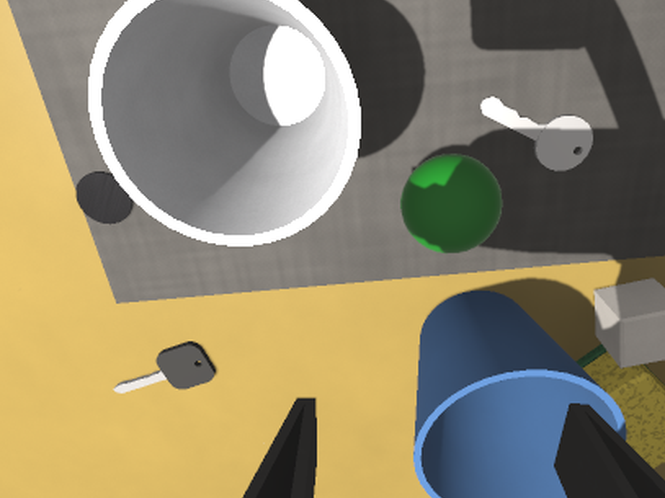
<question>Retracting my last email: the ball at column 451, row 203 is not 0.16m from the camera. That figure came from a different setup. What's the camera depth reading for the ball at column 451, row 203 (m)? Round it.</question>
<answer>About 0.19m from the camera.</answer>
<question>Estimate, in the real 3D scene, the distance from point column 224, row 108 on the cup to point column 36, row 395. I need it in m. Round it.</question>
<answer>Just about 0.22m.</answer>
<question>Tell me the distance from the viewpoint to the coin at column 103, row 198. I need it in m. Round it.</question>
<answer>The depth is 0.24m.</answer>
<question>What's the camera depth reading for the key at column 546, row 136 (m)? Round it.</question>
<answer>Somewhere near 0.21m.</answer>
